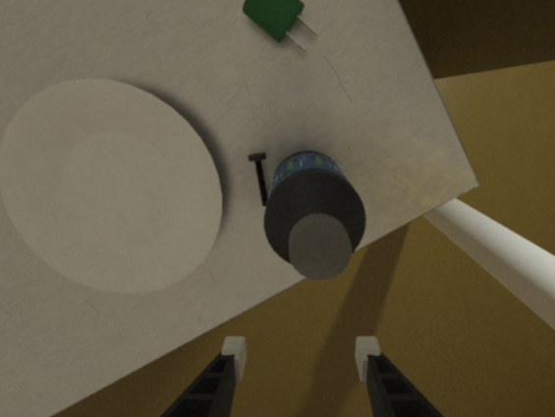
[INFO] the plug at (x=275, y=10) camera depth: 23 centimeters
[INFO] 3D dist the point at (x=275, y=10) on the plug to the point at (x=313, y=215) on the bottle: 15 centimeters
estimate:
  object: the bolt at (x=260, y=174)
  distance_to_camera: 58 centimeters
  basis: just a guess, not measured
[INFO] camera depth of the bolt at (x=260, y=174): 28 centimeters
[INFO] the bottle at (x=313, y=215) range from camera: 17 centimeters
